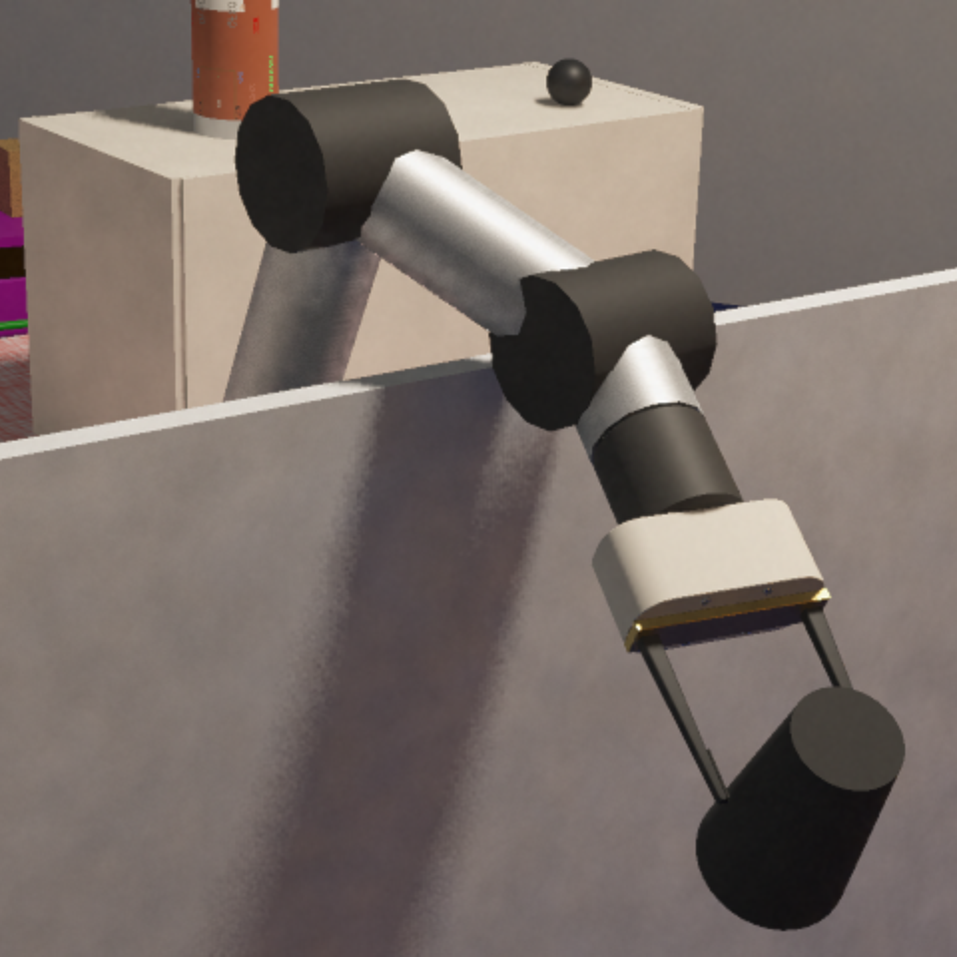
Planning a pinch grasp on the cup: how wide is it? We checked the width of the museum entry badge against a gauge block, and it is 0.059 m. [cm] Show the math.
Depth: about 98.5 cm
Opposite edges: (738, 773), (868, 839)
Apparent size = sqrt((868 - 738)^2 + (839 - 773)^2) = 146 px
Focal length: about 2160 px
True size = depth * apparent size / focal length = 98.5 * 146 / 2160 = 6.7 cm
